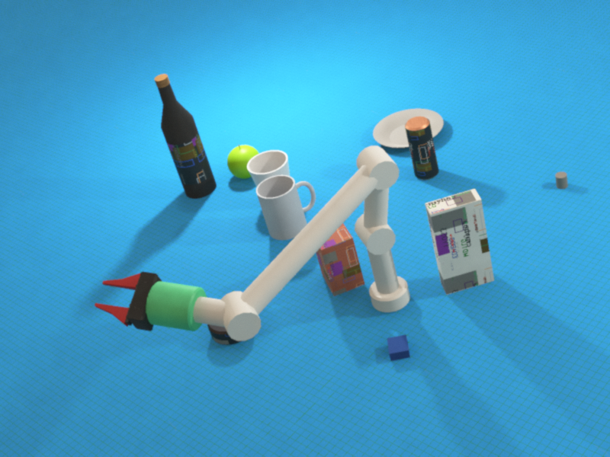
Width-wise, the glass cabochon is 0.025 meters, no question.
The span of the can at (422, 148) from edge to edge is 0.05 meters.
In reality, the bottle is 0.07 meters wide.
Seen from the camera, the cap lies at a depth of 2.01 meters.
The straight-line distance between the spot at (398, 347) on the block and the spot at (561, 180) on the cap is 0.54 meters.
